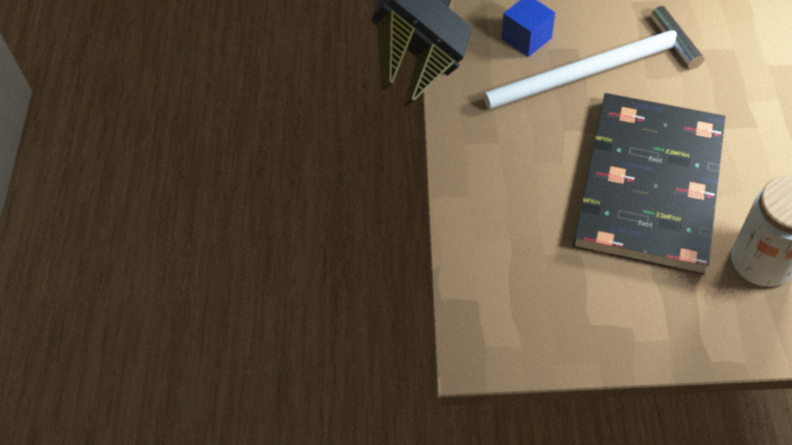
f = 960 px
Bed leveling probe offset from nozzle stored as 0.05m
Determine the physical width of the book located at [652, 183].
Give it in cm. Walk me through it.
Depth: about 126.8 cm
Edge pixels: (589, 170), (716, 195)
Apparent size = sqrt((716 - 589)^2 + (195 - 170)^2) = 129 px
True size = depth * apparent size / focal length = 126.8 * 129 / 960 = 17.0 cm
